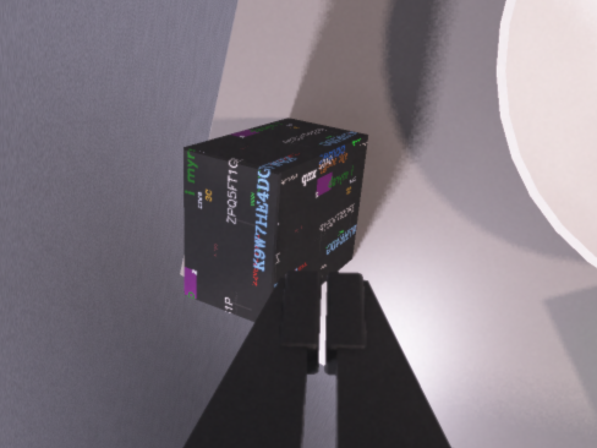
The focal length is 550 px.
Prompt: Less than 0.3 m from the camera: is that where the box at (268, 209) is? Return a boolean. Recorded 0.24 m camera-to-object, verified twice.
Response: True

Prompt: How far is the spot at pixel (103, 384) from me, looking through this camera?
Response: Approx. 1.83 m

